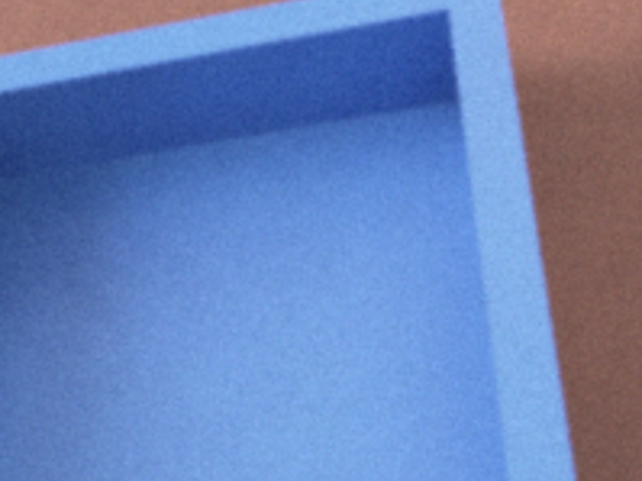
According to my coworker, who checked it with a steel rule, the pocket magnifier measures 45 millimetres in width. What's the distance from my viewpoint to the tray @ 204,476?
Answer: Approximately 182 millimetres
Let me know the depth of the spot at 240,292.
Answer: Approximately 198 millimetres
